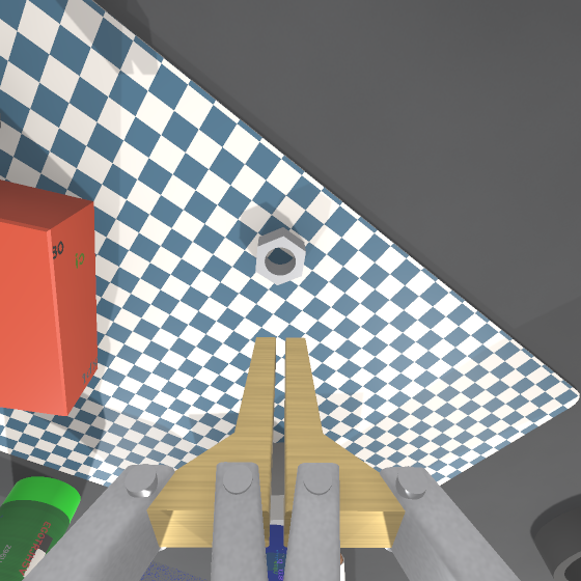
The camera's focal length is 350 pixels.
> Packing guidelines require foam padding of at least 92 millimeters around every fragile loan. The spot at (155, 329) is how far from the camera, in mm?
168 mm
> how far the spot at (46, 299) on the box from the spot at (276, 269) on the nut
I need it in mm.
85 mm
